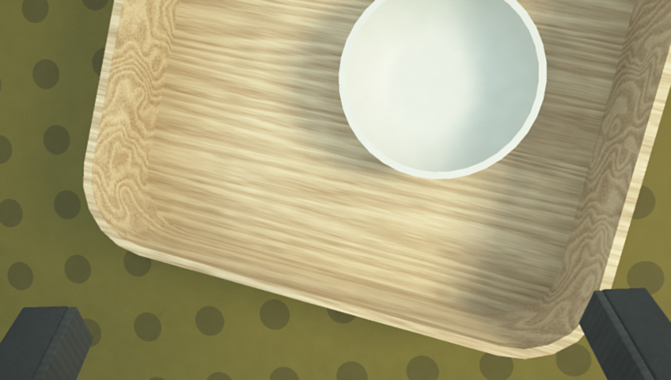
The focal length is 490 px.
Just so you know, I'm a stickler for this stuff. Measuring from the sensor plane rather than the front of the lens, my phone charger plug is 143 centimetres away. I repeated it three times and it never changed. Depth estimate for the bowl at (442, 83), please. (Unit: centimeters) Along the camera's viewing axis, the bowl at (442, 83) is 23.2 cm out.
